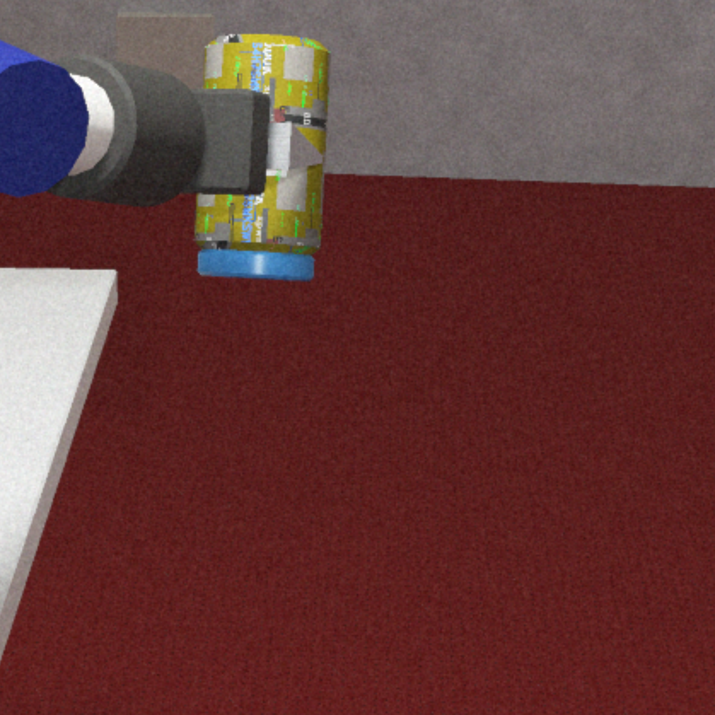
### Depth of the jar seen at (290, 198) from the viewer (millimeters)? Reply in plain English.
The jar seen at (290, 198) sits 1260 mm from the camera.

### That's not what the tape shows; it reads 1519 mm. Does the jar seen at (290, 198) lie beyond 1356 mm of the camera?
Yes.

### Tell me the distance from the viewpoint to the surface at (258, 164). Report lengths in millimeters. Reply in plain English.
The camera sees the surface at (258, 164) at a depth of 1397 mm.

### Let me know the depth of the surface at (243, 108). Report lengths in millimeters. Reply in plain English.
The camera depth at the surface at (243, 108) is 1386 mm.

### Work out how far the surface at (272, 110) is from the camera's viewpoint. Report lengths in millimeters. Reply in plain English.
The distance between the lens and the surface at (272, 110) is 1512 mm.

